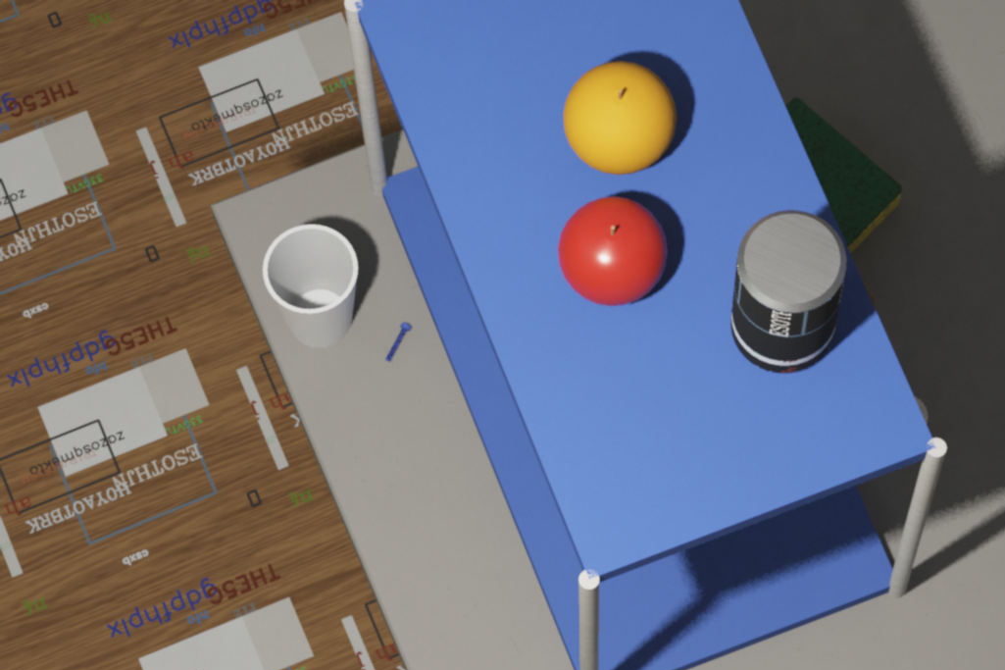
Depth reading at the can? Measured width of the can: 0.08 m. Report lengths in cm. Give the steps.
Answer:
True size ≈ 8.0 cm (given)
Edges: (734, 282), (839, 301)
Apparent size = sqrt((839 - 734)^2 + (301 - 282)^2) = 107 px
Focal length ≈ 3850 px
Distance = focal length * true size / apparent size = 3850 * 8.0 / 107 = 287.9 cm
